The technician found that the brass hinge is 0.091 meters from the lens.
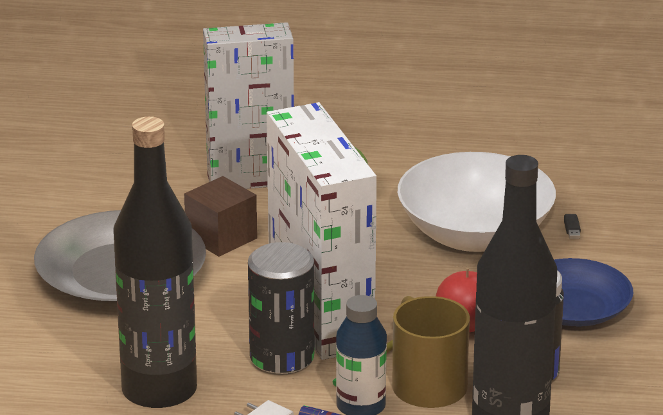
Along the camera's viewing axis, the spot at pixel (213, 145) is 2.86 meters out.
